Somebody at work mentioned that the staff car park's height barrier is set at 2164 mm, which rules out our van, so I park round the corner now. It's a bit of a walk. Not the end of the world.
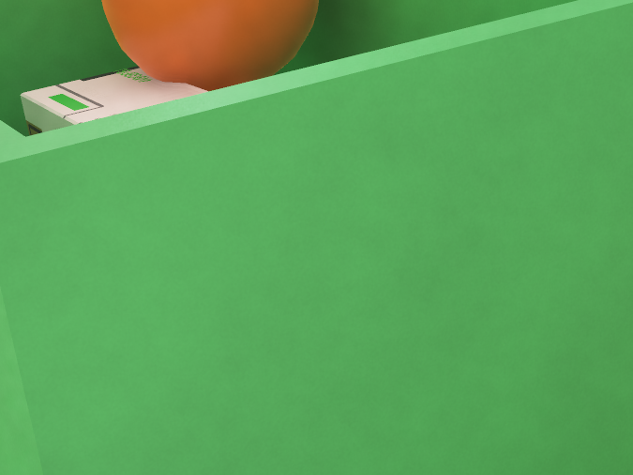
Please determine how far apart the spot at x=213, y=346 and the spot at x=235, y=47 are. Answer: about 202 mm
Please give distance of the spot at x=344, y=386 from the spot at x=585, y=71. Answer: about 90 mm
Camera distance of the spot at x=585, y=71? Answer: about 299 mm
